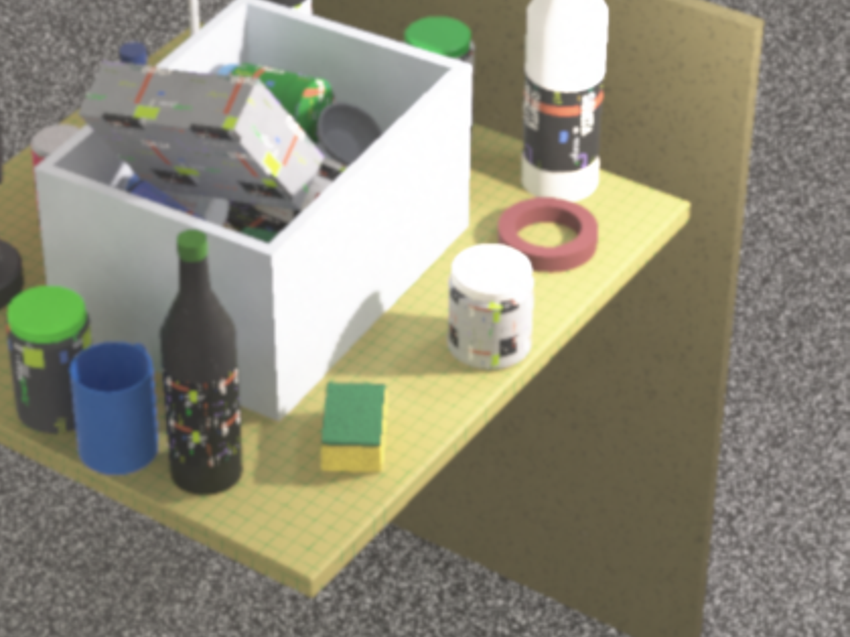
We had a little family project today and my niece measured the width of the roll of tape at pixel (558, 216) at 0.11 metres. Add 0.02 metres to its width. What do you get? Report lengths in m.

0.13 metres

